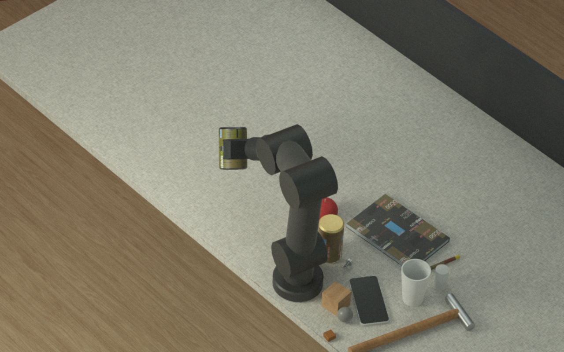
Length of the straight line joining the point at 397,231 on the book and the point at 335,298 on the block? 32 cm.
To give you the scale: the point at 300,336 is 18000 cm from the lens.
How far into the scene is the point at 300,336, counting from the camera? It looks closer to 612 cm, so I'd double-check that 18000 cm.
